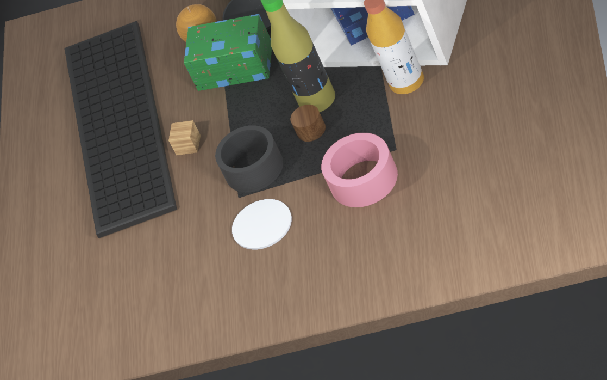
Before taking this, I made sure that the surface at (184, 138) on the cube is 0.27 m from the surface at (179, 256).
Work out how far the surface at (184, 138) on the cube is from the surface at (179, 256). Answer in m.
The stated value is 0.27 m.
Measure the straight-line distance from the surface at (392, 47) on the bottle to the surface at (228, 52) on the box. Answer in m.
It comes to 0.38 m.
